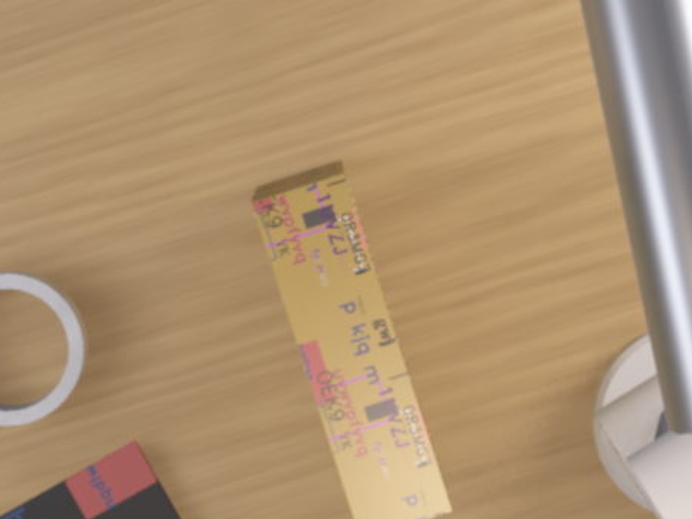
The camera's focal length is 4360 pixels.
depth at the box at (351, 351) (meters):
2.45
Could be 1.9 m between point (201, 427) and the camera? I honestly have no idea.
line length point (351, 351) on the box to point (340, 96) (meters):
0.33
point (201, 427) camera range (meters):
2.74
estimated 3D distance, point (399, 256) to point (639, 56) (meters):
0.35
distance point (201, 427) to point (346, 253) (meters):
0.33
